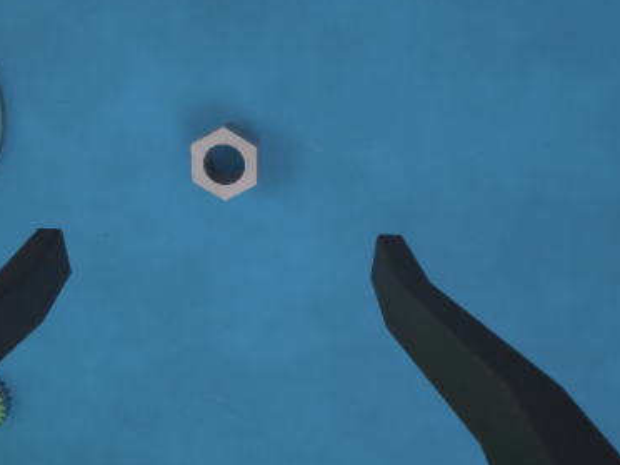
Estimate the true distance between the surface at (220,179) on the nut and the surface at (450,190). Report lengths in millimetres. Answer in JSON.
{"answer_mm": 116}
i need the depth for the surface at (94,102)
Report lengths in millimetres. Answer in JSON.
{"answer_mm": 222}
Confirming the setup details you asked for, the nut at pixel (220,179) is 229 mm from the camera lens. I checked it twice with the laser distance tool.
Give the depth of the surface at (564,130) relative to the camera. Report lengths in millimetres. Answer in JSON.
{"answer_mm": 228}
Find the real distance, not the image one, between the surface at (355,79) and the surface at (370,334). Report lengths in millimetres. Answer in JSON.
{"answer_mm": 144}
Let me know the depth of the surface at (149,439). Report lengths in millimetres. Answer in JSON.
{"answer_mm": 318}
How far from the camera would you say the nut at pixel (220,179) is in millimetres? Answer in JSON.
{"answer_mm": 229}
